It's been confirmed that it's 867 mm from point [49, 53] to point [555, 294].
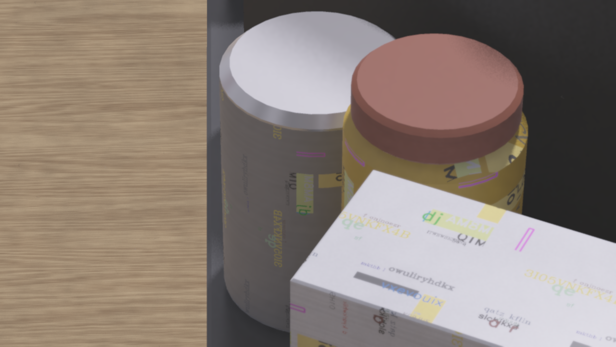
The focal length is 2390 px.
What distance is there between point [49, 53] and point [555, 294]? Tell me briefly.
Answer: Point [49, 53] and point [555, 294] are 867 mm apart.
